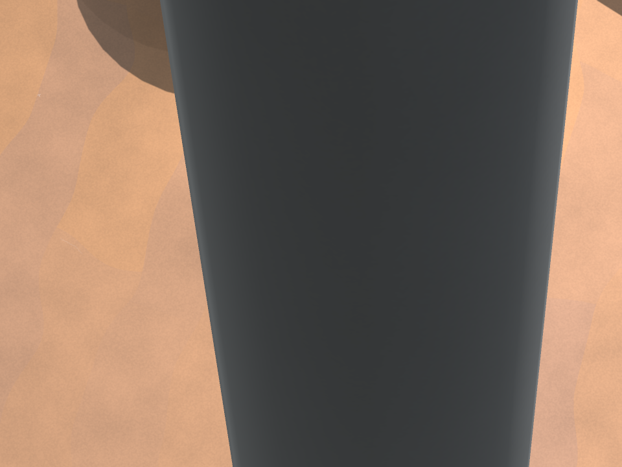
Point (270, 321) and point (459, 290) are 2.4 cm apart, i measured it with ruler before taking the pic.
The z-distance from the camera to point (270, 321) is 27.3 cm.
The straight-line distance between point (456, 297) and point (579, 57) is 64 cm.
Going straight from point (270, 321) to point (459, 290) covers 2.4 cm.
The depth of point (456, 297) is 26.5 cm.
